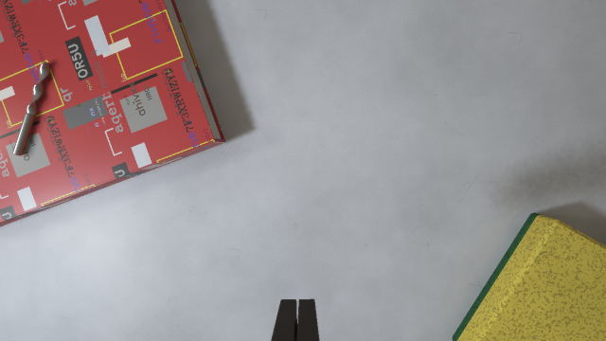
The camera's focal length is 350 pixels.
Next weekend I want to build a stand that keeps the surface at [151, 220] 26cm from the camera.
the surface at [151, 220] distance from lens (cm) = 24.3
